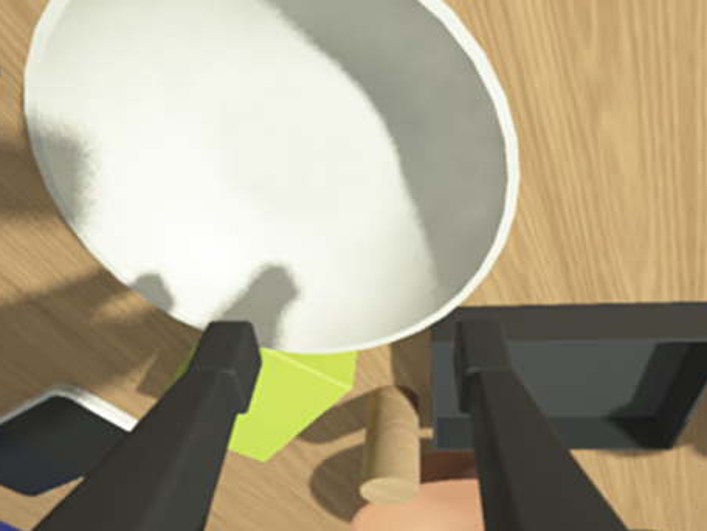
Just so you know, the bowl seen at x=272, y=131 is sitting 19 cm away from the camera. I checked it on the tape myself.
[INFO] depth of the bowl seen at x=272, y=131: 19 cm
